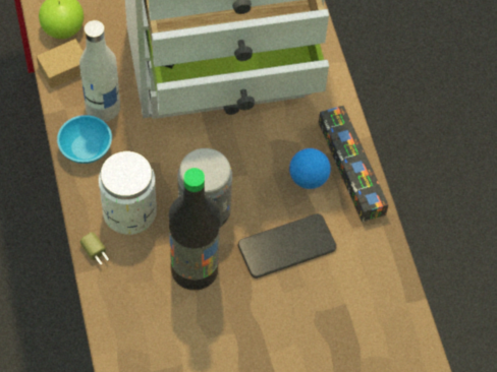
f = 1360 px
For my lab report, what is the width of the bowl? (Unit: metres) 0.09 m.
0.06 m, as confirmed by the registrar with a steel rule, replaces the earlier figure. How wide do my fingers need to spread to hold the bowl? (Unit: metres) 0.06 m.
